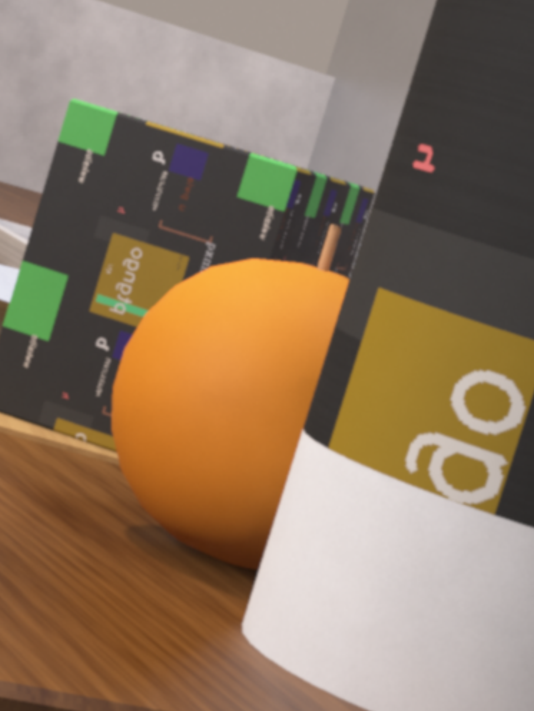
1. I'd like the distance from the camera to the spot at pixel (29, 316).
~632 millimeters
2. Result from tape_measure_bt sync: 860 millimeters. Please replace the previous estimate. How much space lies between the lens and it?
860 millimeters
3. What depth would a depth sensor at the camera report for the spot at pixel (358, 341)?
~594 millimeters
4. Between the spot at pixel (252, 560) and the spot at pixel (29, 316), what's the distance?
~199 millimeters
